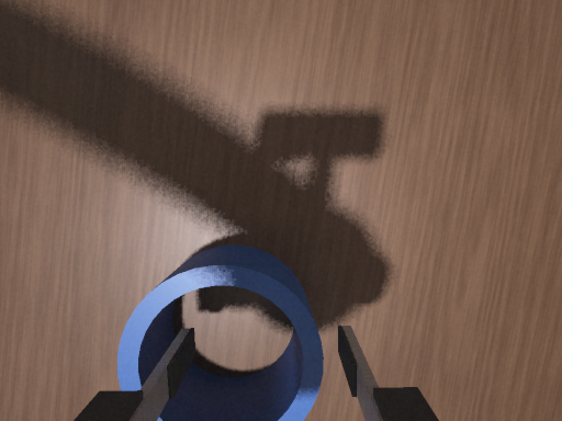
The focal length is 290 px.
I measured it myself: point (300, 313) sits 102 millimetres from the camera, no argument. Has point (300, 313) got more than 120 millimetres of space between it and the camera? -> No
